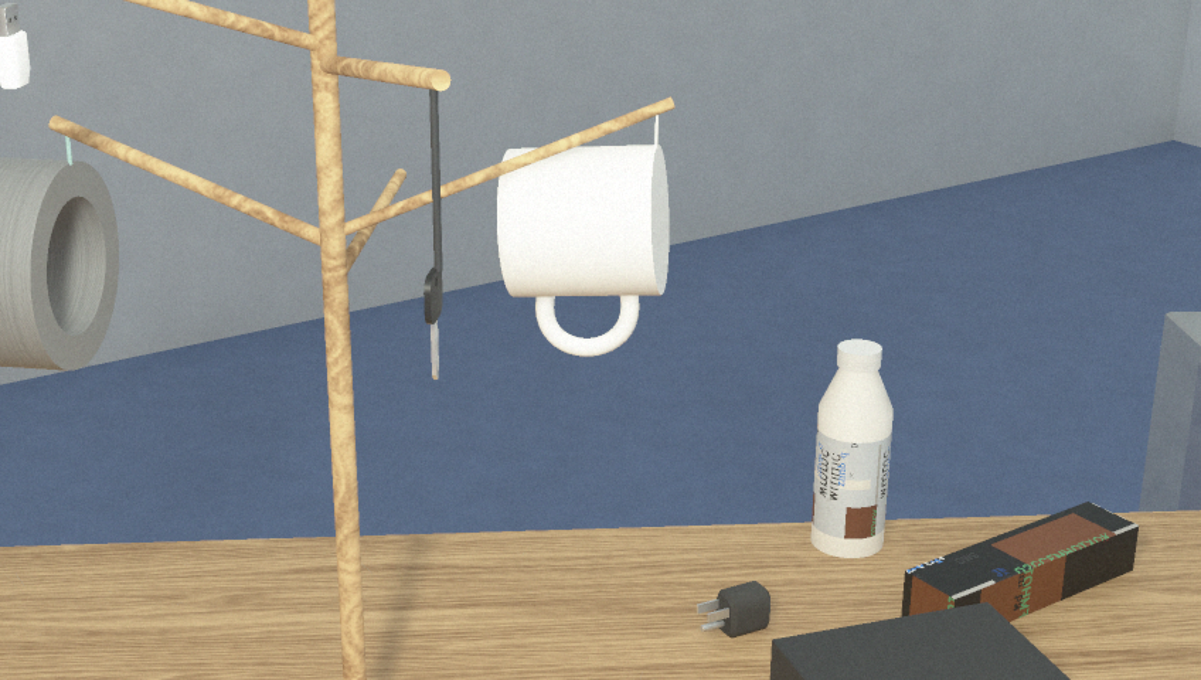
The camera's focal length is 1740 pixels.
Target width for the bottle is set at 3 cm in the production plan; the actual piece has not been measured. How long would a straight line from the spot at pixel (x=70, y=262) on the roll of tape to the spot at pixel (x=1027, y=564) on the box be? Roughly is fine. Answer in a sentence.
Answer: It comes to 63 cm.
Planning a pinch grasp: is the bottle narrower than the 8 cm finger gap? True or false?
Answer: true
